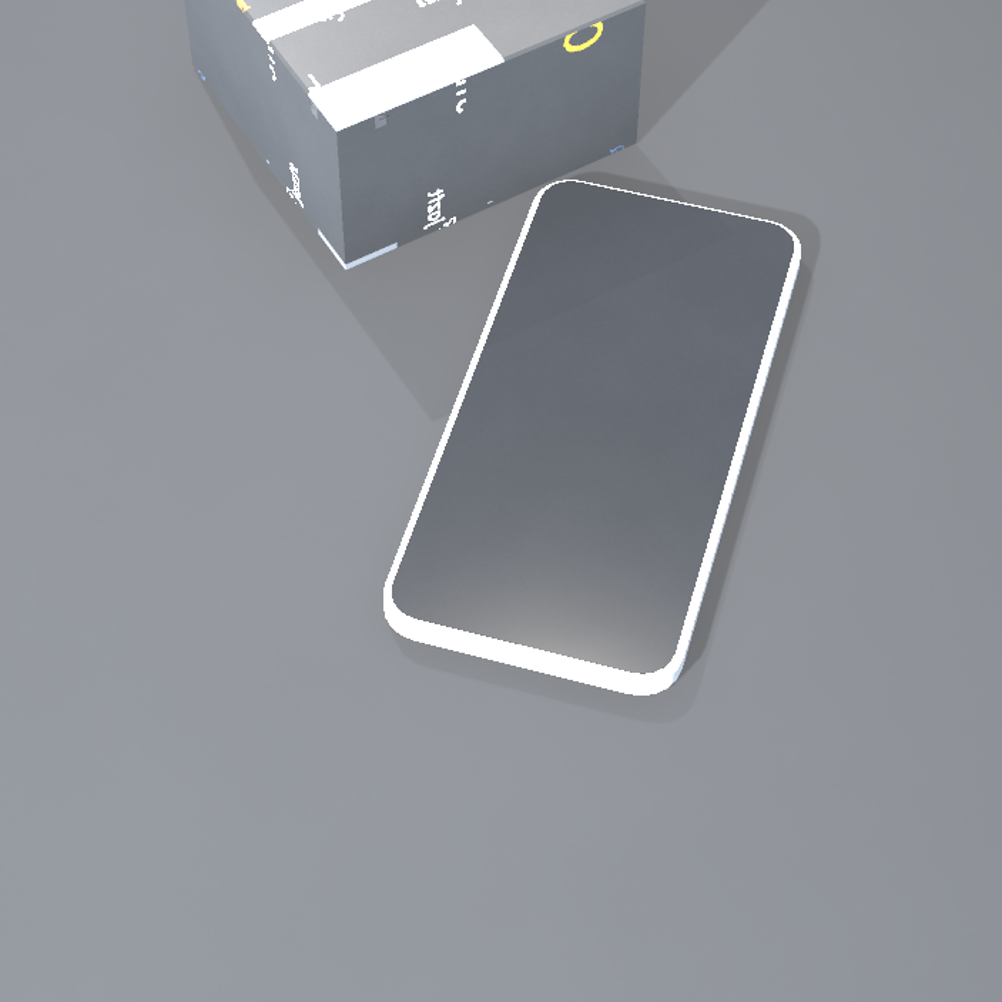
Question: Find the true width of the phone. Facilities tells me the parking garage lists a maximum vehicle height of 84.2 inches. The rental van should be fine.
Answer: Maybe 3 inches.

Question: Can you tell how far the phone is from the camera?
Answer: I'd say 25.3 inches.

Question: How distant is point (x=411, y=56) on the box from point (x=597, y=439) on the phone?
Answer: I'd say 4.5 inches.

